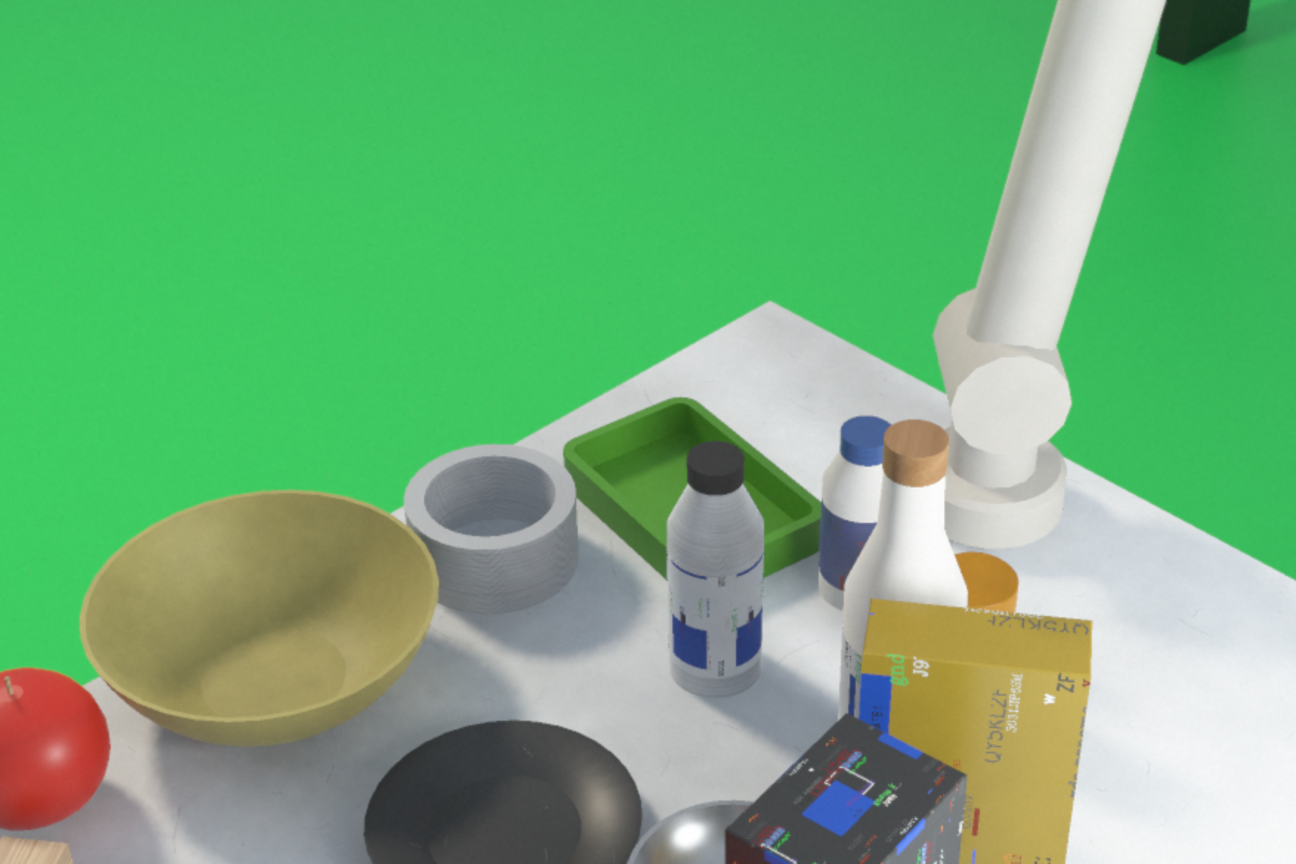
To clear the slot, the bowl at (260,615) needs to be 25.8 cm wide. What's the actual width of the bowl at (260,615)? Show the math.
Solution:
Depth: about 118.9 cm
Edges: (80, 618), (432, 618)
Size in pixels = 432 - 80 = 352 px
Focal length: about 2210 px
Real size = depth * size in pixels / focal length = 118.9 * 352 / 2210 = 18.9 cm
